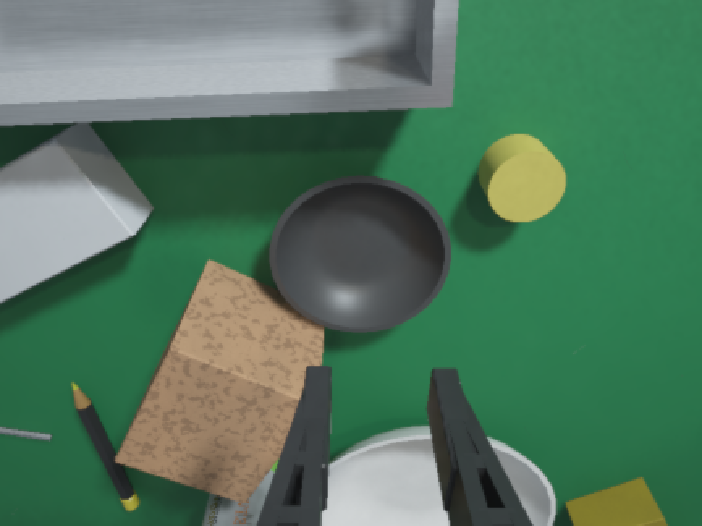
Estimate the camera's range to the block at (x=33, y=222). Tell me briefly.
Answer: The block at (x=33, y=222) is at a depth of 9 inches.
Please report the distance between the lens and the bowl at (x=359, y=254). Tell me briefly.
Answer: The distance from the camera to the bowl at (x=359, y=254) is 10.4 inches.
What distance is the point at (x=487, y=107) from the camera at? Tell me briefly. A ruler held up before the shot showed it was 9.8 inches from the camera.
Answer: In camera coordinates, the point at (x=487, y=107) has a depth of 9.8 inches.
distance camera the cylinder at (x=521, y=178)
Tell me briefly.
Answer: The cylinder at (x=521, y=178) has a depth from the camera of 9.5 inches.
